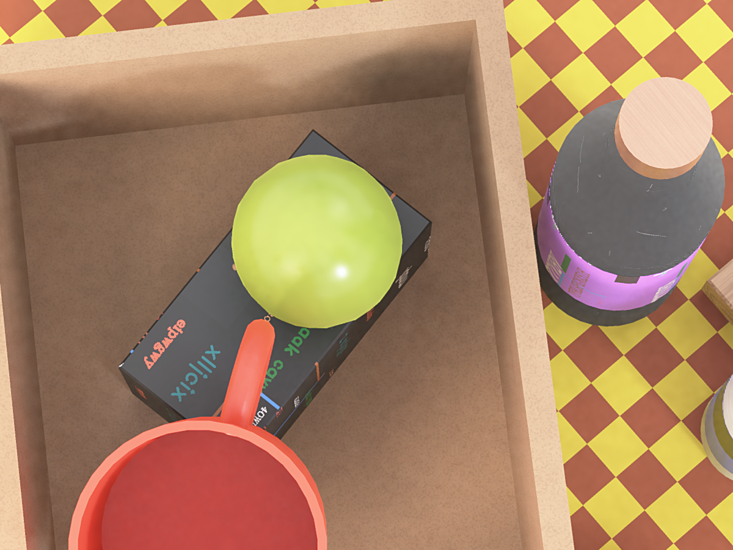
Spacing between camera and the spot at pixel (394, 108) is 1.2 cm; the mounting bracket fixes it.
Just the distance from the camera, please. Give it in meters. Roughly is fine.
Roughly 1.22 m. The 1.2 cm figure must have the wrong number or unit.
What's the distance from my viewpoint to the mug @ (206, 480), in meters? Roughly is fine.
1.12 m
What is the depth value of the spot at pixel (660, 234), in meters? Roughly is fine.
1.05 m
